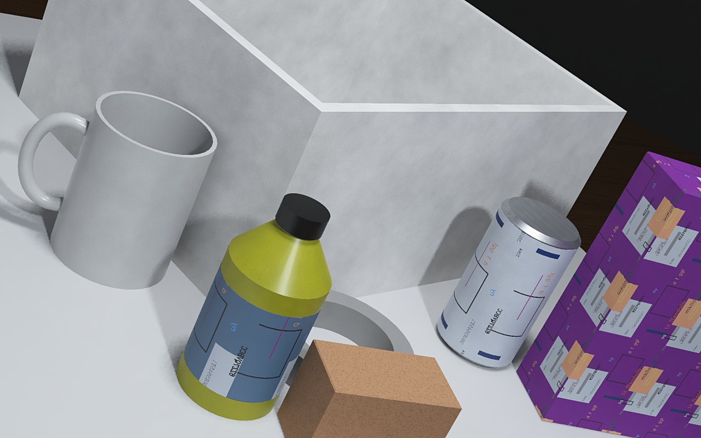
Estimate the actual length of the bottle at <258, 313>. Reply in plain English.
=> 0.146 metres, roughly.
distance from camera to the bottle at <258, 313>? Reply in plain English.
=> Estimated at 0.656 metres.
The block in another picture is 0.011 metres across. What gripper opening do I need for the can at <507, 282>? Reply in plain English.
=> Somewhere near 0.064 metres.
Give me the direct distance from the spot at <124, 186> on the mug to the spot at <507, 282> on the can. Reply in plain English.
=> 0.291 metres
